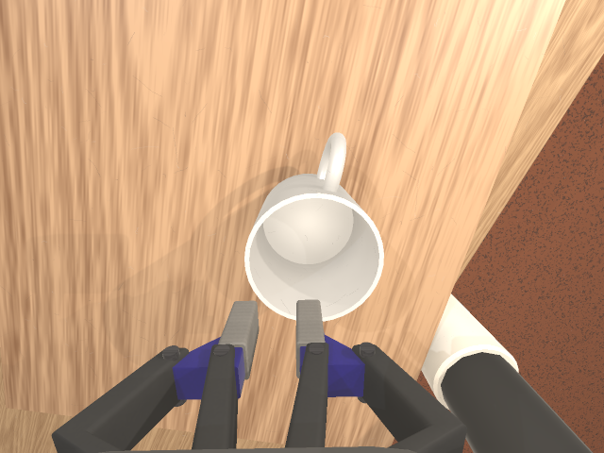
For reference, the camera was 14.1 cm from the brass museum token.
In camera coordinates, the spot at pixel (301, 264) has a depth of 28.8 cm.
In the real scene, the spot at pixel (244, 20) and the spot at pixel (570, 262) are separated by 137.6 cm, point to point.
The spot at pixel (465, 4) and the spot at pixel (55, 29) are 31.6 cm apart.
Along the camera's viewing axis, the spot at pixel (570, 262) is 110.7 cm out.
